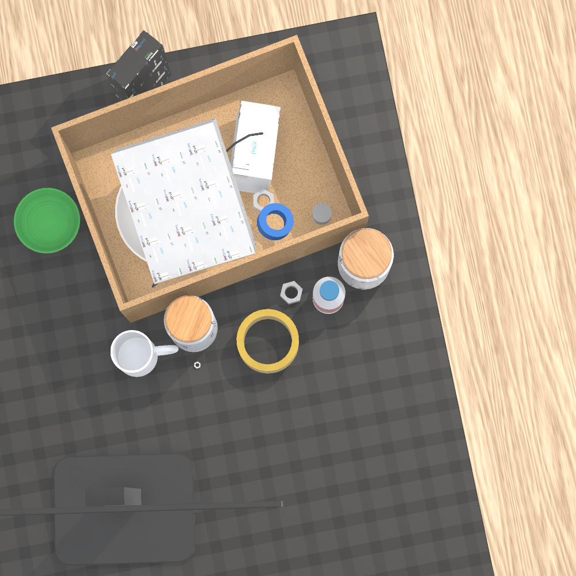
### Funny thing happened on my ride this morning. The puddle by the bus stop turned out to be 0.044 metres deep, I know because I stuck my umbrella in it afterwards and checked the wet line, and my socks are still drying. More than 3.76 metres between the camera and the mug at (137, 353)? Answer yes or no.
No.

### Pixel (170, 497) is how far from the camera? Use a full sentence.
Along the camera's viewing axis, pixel (170, 497) is 2.73 metres out.

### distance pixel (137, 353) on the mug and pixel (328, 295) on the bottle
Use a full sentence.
Between pixel (137, 353) on the mug and pixel (328, 295) on the bottle, the distance is 0.33 metres.

